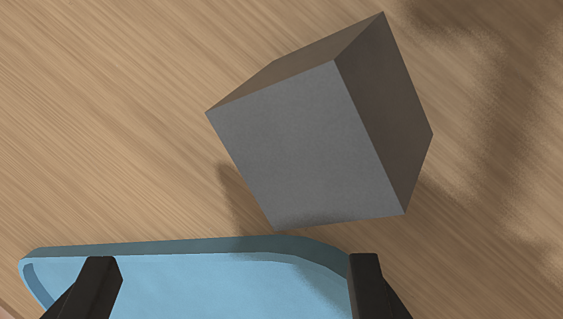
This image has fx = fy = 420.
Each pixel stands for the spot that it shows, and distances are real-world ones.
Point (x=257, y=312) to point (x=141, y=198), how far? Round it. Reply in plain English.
Between point (x=257, y=312) and point (x=141, y=198), the distance is 9 centimetres.
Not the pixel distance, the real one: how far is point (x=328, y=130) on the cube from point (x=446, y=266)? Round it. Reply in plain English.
The vector from point (x=328, y=130) on the cube to point (x=446, y=266) has a length of 9 centimetres.
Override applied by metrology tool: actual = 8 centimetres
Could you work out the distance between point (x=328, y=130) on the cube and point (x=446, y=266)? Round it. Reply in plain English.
The straight-line distance between point (x=328, y=130) on the cube and point (x=446, y=266) is 8 centimetres.
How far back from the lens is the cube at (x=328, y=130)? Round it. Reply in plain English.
The camera is separated from the cube at (x=328, y=130) by 9 centimetres.
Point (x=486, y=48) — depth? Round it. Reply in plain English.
Along the camera's viewing axis, point (x=486, y=48) is 10 centimetres out.
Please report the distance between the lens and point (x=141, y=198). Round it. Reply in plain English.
Measured from the camera, point (x=141, y=198) is 20 centimetres away.
